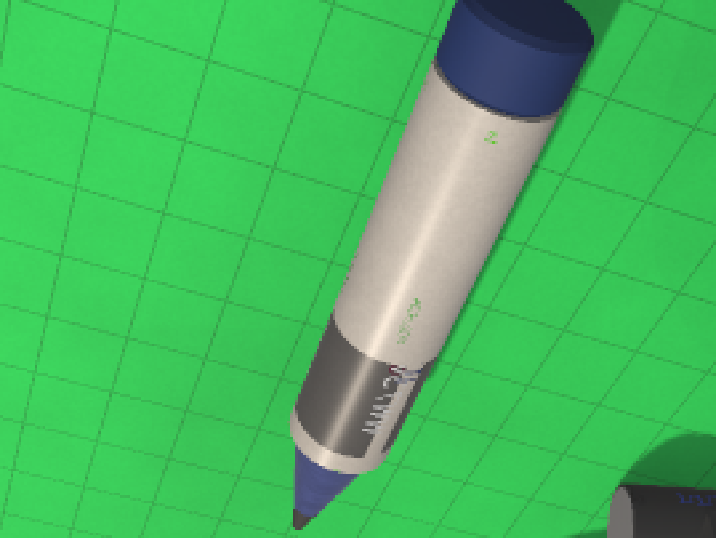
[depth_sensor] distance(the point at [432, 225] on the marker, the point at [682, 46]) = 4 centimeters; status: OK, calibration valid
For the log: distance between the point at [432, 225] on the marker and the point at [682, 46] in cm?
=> 4 centimetres.
